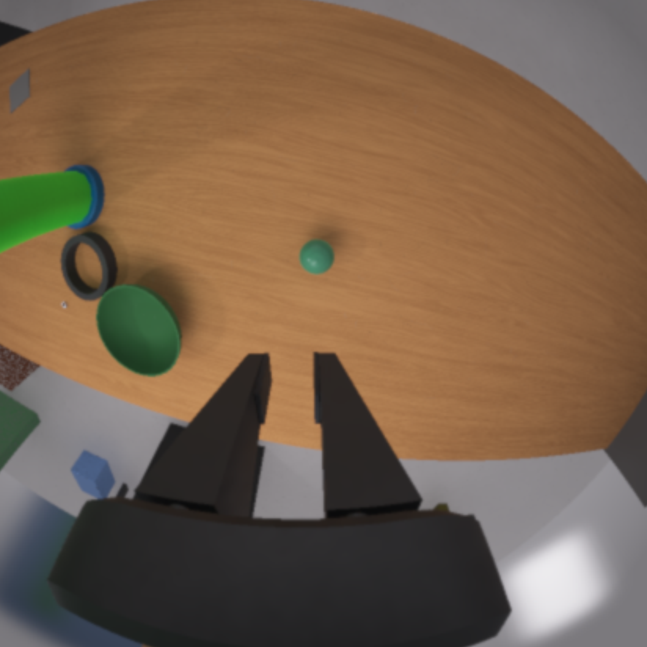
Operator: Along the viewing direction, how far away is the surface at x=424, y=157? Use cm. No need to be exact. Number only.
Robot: 30
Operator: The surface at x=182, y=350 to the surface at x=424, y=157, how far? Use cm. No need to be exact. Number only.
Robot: 41
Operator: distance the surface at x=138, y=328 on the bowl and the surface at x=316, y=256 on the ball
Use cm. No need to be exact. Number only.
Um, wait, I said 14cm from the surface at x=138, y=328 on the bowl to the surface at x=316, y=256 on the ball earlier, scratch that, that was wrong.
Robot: 28
